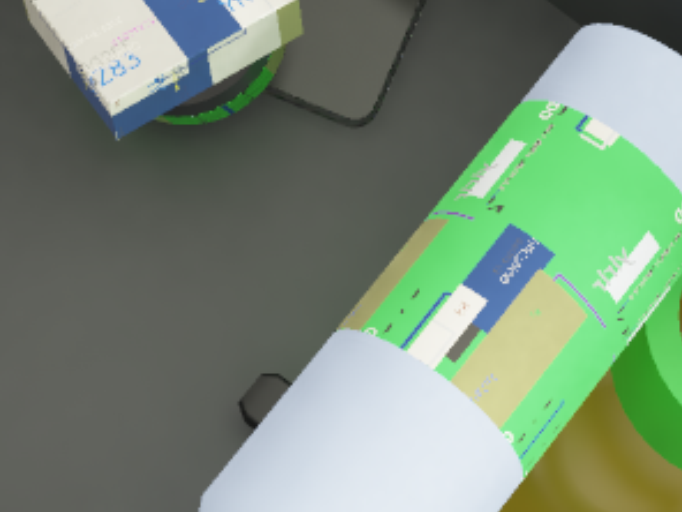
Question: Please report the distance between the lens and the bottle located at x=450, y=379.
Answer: around 111.1 cm

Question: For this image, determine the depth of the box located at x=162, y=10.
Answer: around 123.4 cm

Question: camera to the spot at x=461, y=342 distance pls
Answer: around 111.6 cm

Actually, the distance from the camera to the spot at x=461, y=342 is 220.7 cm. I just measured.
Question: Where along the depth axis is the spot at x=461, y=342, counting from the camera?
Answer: 220.7 cm

